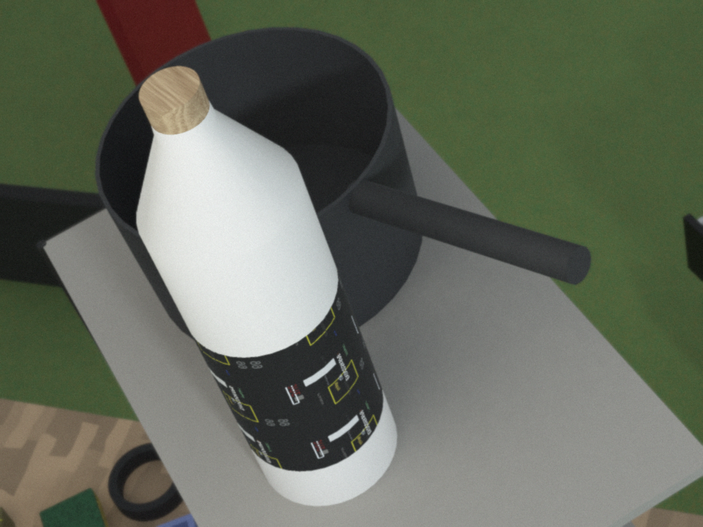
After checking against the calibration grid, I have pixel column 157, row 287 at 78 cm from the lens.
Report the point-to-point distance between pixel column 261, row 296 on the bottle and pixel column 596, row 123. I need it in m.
~1.975 m
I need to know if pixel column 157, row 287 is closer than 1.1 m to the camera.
yep
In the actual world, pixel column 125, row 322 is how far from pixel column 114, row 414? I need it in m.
~1.556 m
